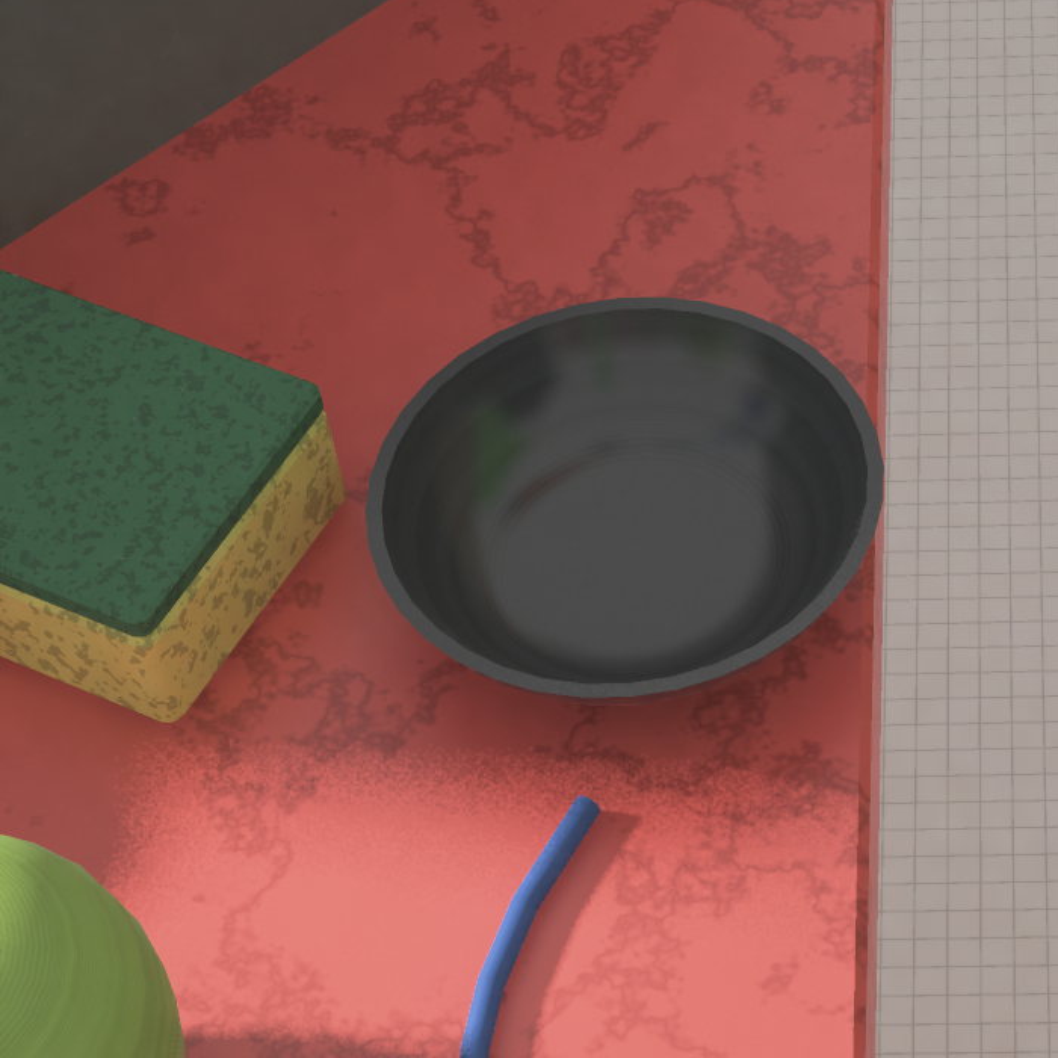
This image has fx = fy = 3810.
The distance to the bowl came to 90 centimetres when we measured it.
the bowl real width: 11.8 centimetres
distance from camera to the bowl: 90 centimetres
